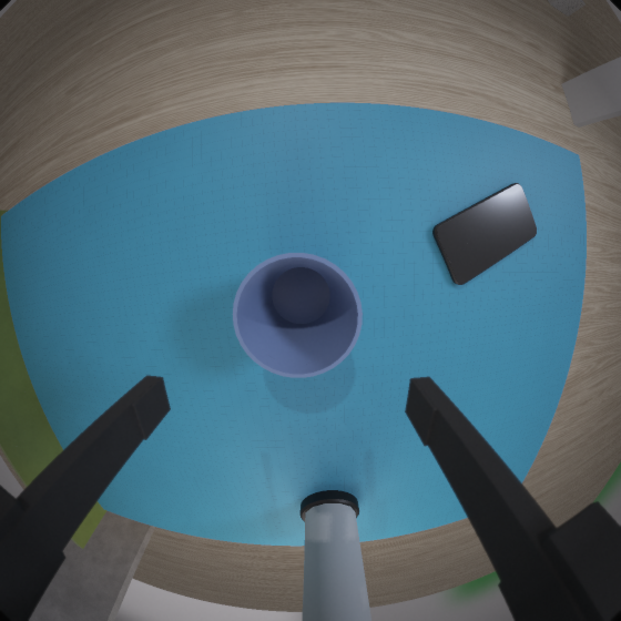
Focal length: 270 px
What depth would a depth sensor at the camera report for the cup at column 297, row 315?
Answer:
259 mm
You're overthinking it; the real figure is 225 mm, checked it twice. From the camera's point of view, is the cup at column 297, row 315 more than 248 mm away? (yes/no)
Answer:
No
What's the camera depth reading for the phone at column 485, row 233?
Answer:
202 mm
